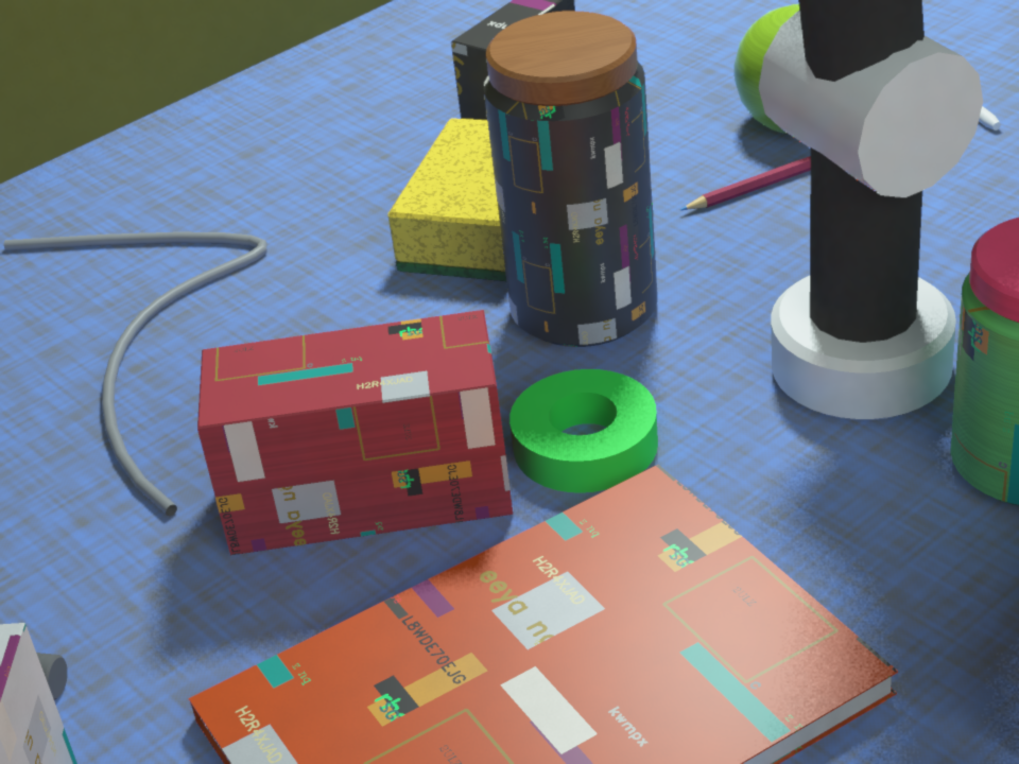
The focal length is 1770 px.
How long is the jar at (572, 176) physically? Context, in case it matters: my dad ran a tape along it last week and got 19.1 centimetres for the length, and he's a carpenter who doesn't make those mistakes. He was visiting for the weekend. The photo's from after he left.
19.1 centimetres end to end.
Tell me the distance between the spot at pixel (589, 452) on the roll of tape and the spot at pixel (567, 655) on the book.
13.9 centimetres
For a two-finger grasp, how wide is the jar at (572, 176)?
8.7 centimetres wide.
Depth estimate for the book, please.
82.6 centimetres.
